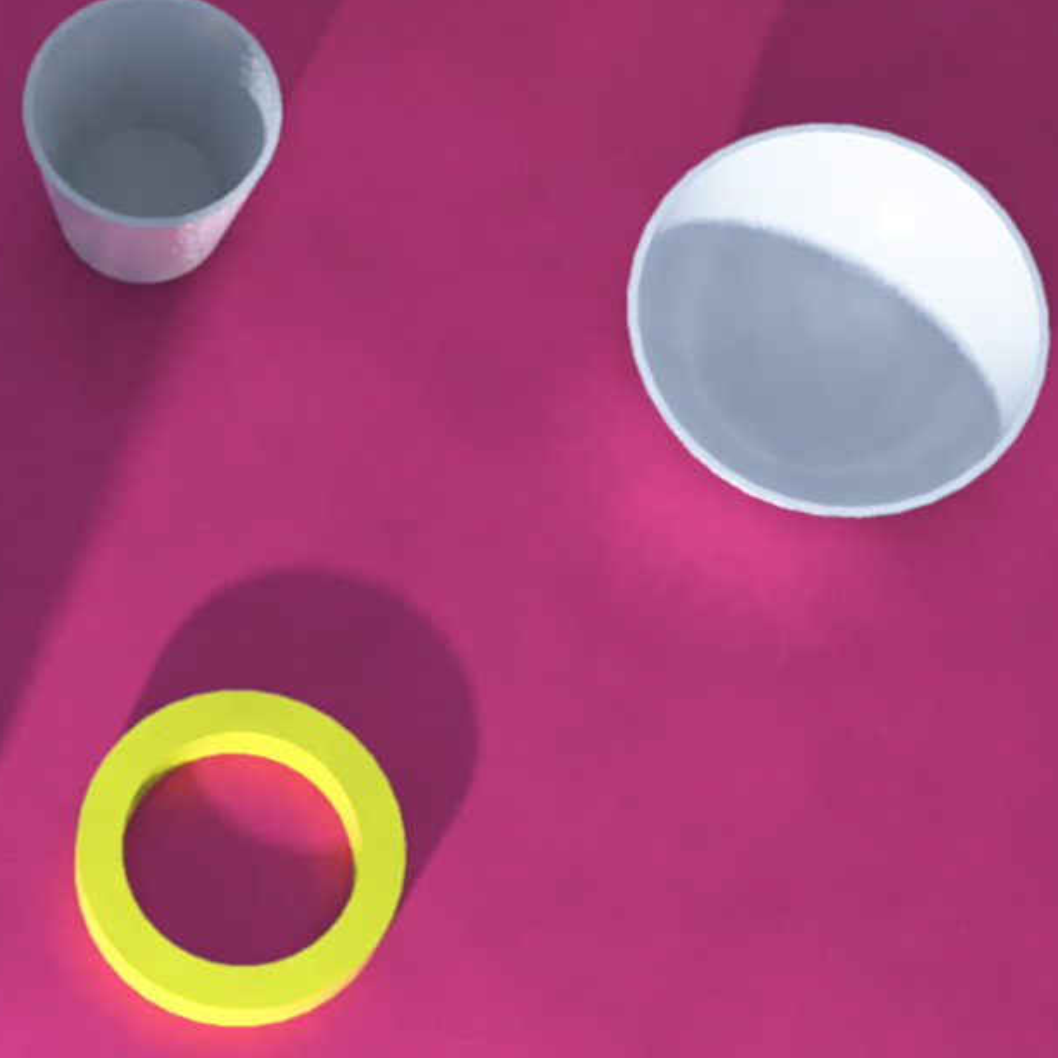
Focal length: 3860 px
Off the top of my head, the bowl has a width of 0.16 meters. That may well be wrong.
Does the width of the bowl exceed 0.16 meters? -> No.
